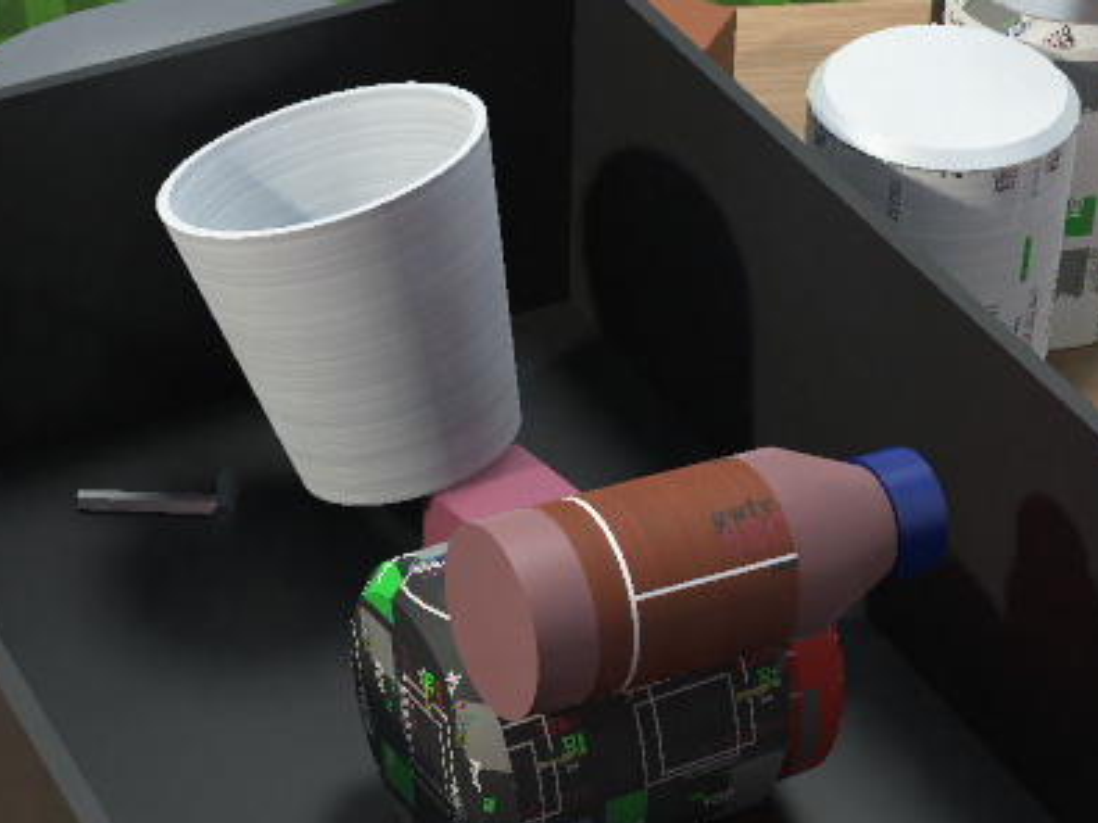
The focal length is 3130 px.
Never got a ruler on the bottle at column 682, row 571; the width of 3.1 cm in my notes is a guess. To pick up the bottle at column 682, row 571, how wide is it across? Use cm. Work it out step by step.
Depth: about 69.5 cm
Edges: (673, 471), (722, 660)
Size in pixels = sqrt((722 - 673)^2 + (660 - 471)^2) = 195 px
Real size = depth * size in pixels / focal length = 69.5 * 195 / 3130 = 4.3 cm
